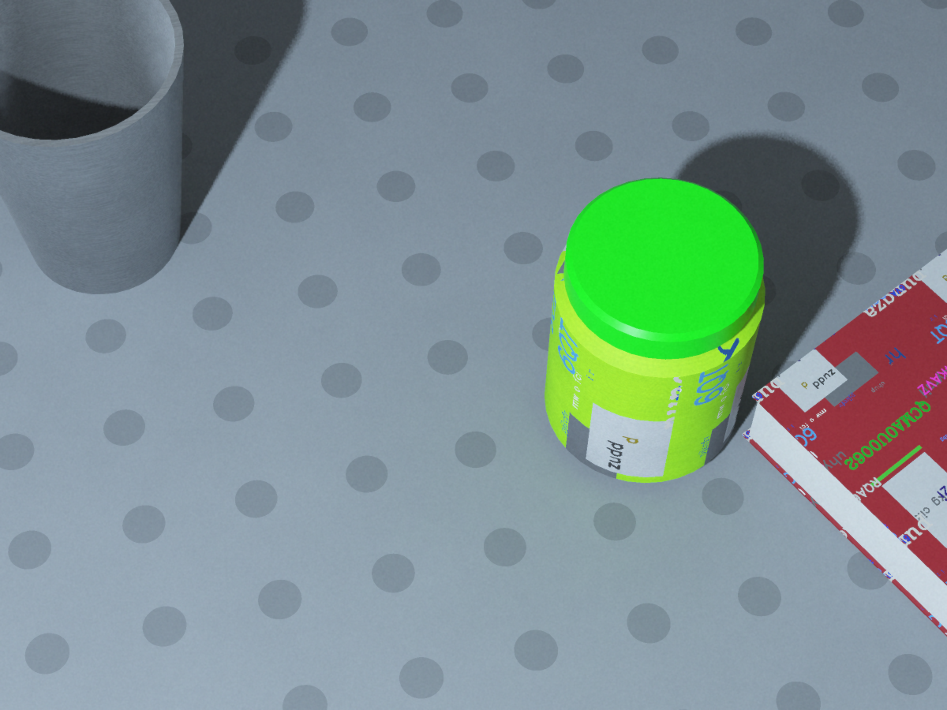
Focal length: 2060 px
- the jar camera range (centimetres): 67.7
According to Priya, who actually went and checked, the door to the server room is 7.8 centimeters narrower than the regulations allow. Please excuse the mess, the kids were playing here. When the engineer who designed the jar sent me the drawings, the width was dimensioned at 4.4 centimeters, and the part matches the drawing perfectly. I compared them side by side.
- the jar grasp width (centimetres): 4.4
